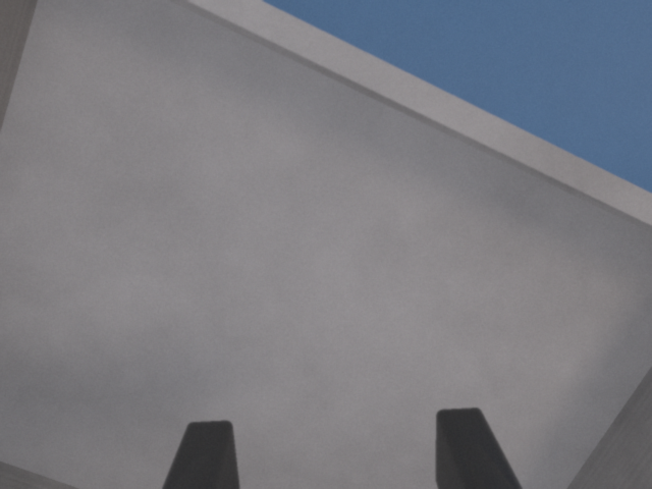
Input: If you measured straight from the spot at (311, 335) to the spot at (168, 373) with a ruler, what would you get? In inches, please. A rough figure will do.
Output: 2 in
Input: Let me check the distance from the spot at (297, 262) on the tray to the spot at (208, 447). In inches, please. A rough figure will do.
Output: 3 in
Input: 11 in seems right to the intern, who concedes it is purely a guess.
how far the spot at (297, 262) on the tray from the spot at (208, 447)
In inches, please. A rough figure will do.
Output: 3 in
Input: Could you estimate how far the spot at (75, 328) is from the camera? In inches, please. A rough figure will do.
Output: 7 in
